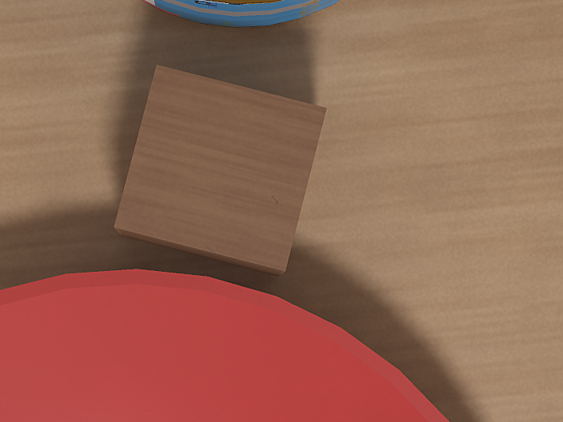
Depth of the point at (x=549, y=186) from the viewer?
37 cm
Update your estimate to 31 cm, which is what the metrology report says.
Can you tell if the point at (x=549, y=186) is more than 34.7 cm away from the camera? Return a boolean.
false
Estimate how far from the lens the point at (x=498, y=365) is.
30.7 cm
